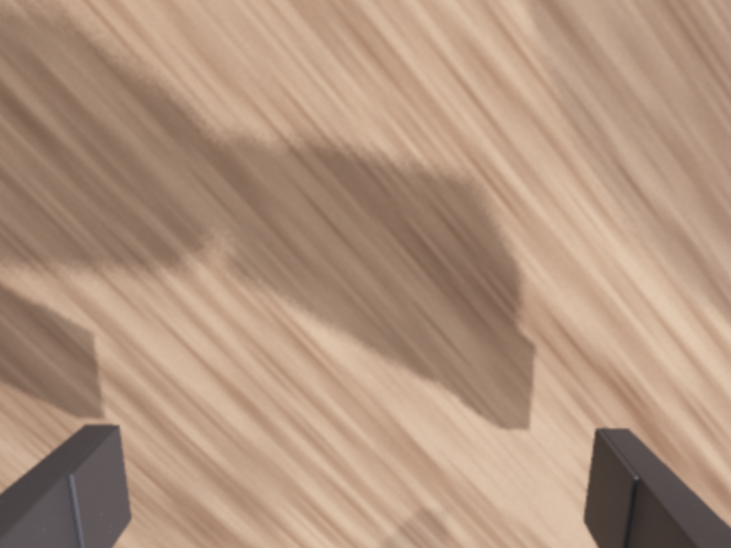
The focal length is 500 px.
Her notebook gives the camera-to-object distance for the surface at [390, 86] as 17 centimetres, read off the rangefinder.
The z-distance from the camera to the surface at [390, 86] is 17 centimetres.
